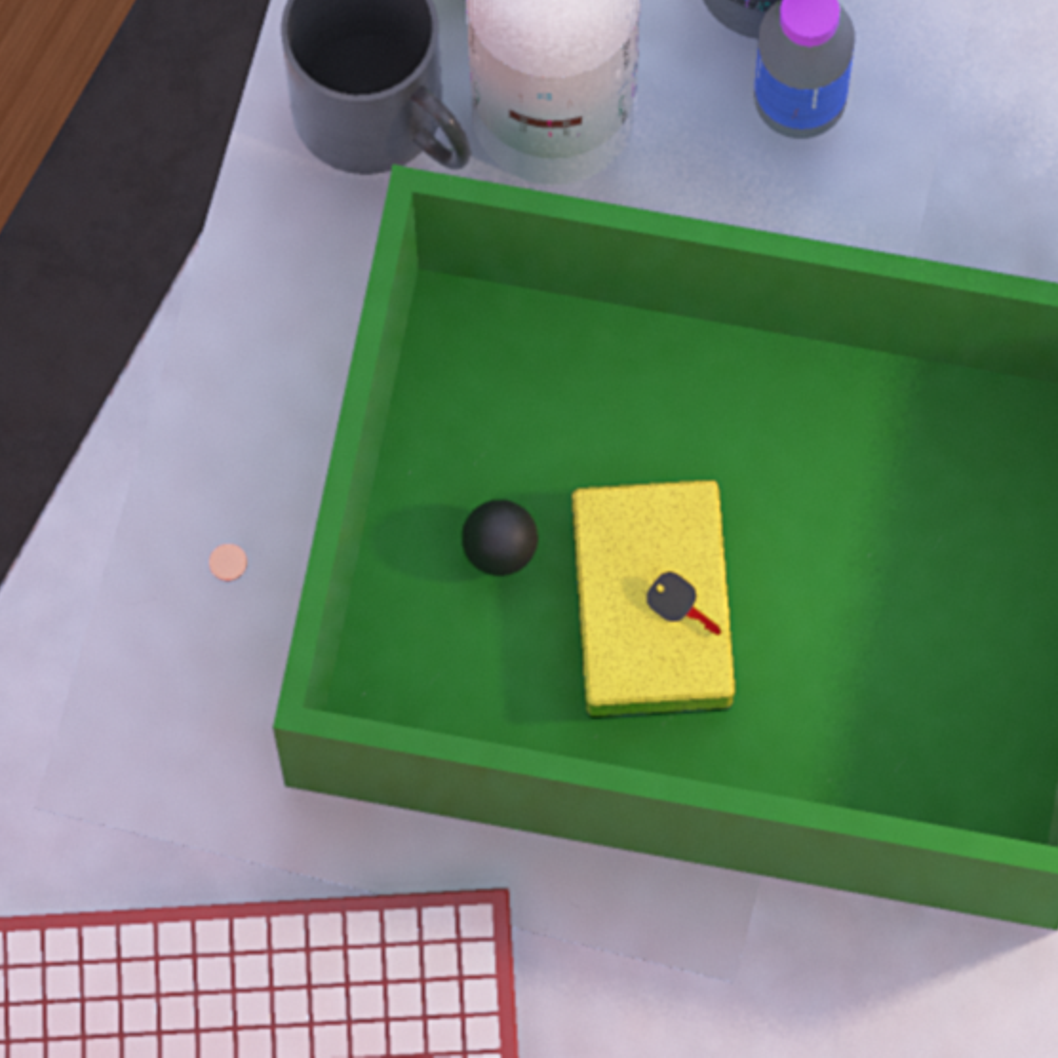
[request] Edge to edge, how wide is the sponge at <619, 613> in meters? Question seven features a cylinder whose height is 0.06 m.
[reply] About 0.07 m.
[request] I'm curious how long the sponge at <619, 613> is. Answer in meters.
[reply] About 0.12 m.
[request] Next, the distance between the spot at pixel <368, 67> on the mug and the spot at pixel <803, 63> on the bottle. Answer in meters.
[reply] About 0.25 m.
